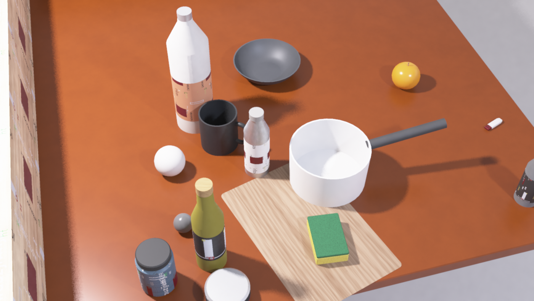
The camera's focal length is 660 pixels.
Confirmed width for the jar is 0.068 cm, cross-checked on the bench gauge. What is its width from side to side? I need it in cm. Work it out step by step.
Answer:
0.068 cm can't be right, so I'll go by the picture.
Distance ≈ 118.8 cm
Edge pixels: (137, 270), (174, 263)
Apparent size = √((174 − 137)² + (270 − 263)²) = 38 px
Real size = distance × apparent size ÷ focal length = 118.8 × 38 ÷ 660 = 6.8 cm
